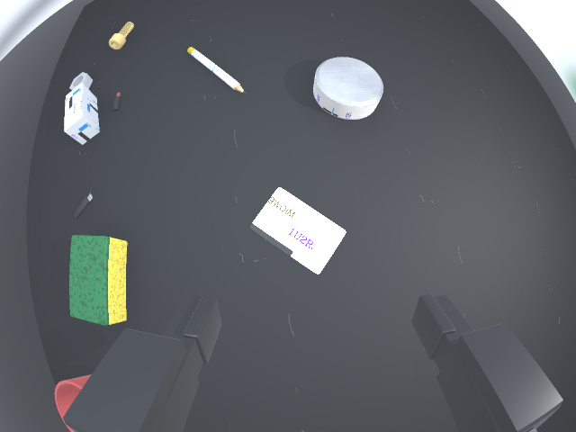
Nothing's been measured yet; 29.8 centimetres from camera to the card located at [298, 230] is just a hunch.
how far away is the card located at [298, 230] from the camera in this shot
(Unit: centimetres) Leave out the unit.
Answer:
25.5
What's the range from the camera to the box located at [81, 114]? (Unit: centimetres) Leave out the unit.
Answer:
24
